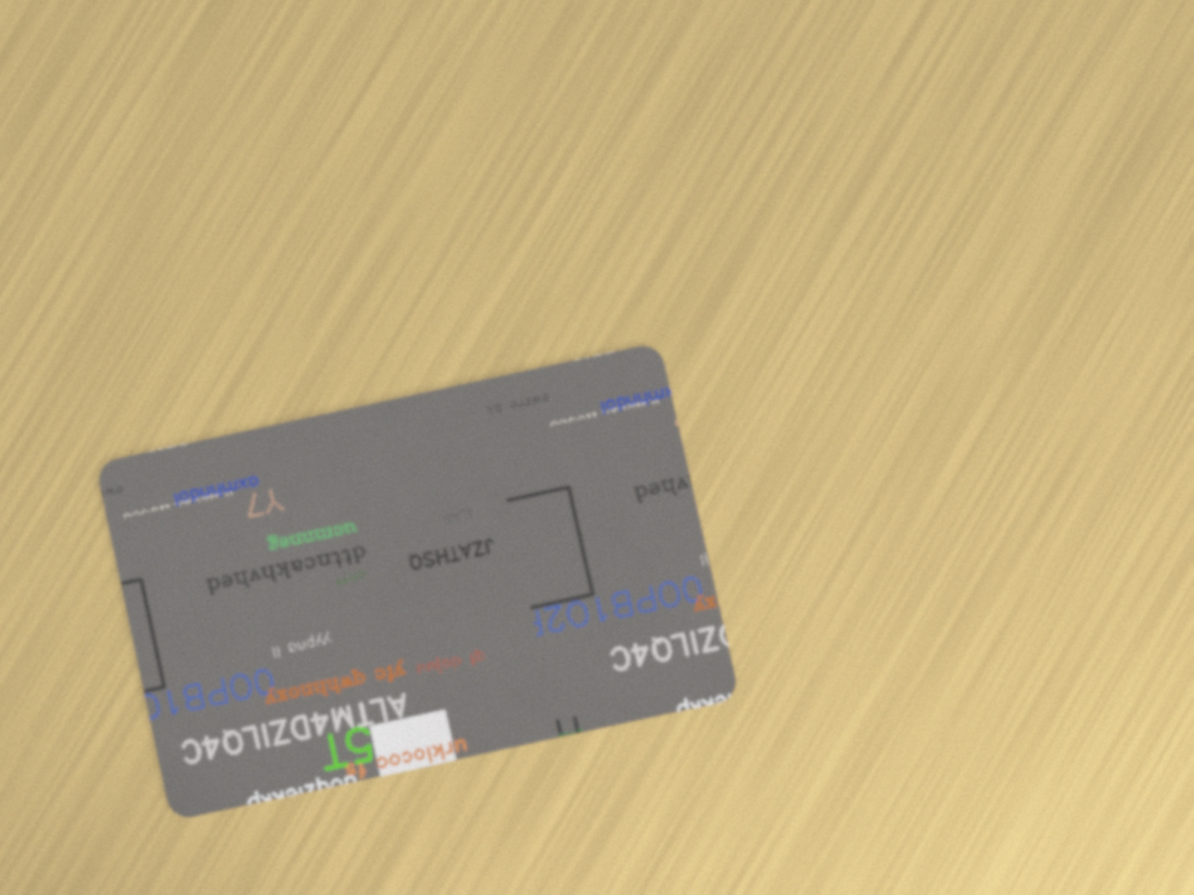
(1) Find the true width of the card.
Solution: 2.1 in
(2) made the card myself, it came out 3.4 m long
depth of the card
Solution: 19.7 in
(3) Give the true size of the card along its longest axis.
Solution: 3.4 m can't be right. It looks like about 3.4 in.
